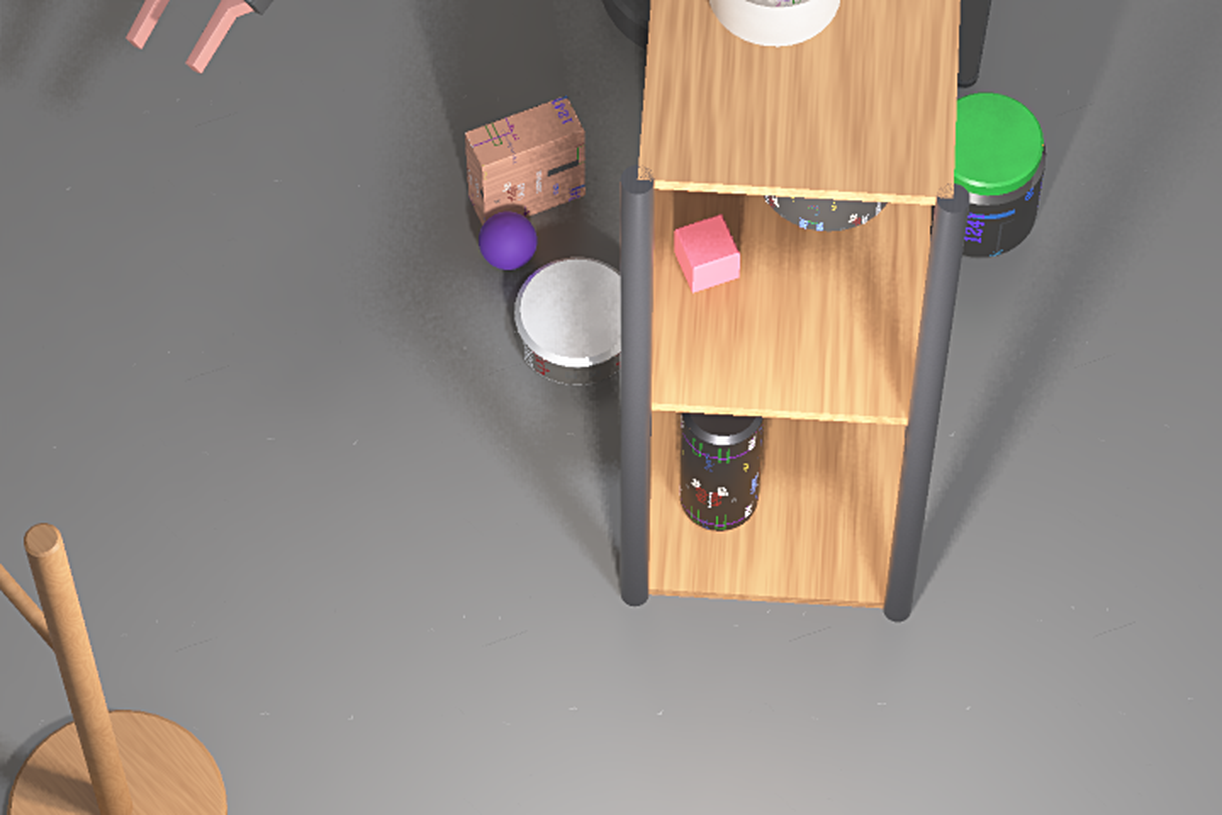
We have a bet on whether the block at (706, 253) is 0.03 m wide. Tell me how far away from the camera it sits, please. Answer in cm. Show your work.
Actual size: about 3.5 cm
Edges: (679, 262), (734, 244)
Size in the image = sqrt((734 - 679)^2 + (262 - 244)^2) = 58 px
Focal length: about 4250 px
Distance from the camera = focal length * actual size / size in the image = 4250 * 3.5 / 58 = 256.5 cm
